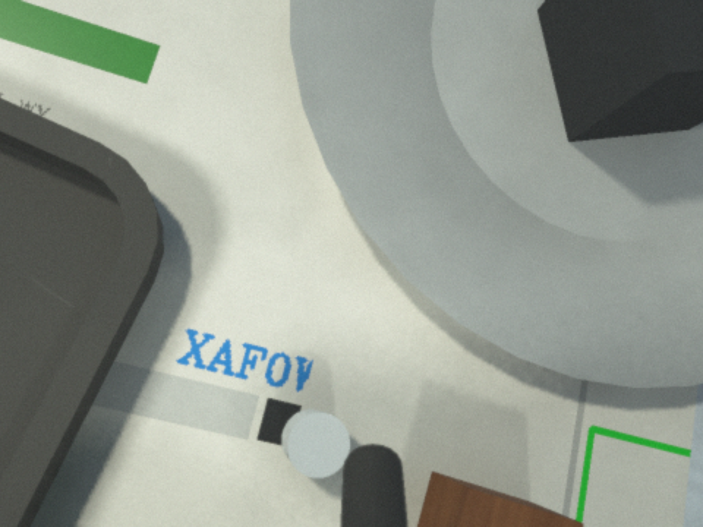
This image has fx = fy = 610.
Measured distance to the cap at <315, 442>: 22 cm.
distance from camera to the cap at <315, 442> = 22 cm
